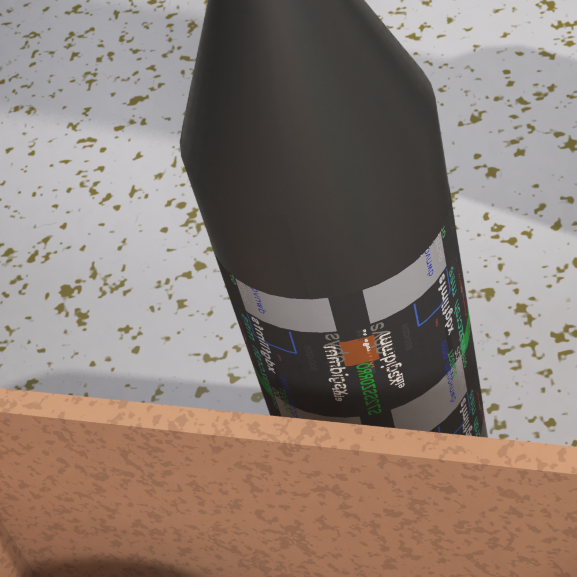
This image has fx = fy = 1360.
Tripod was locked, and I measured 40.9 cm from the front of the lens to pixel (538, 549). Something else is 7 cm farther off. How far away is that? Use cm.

47.9 cm

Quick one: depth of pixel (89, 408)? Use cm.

42.6 cm

